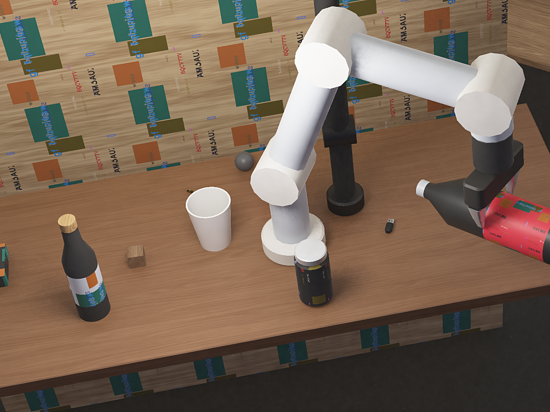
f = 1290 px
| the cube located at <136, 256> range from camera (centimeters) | 243 |
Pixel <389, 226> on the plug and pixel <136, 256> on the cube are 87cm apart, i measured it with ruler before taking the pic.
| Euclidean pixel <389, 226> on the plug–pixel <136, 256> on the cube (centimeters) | 87 |
